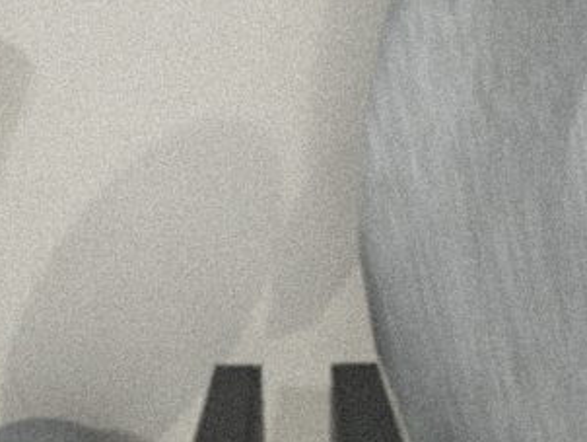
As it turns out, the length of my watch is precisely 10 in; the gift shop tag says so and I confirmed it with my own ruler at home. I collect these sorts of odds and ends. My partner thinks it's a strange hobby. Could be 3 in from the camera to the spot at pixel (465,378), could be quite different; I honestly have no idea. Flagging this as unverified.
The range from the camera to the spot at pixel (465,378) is 5 in.
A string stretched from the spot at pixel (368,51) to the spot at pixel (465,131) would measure 1 in.
